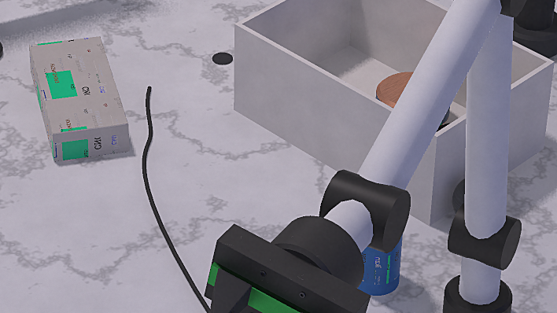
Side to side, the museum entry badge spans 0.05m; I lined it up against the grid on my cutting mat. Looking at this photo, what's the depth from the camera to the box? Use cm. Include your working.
True span ~ 9.1 cm
Edges: (40, 108), (117, 88)
Span in pixels = sqrt((117 - 40)**2 + (108 - 88)**2) = 80 px
Focal length ~ 1920 px
Distance = focal length * true span / span in pixels = 1920 * 9.1 / 80 = 218.4 cm
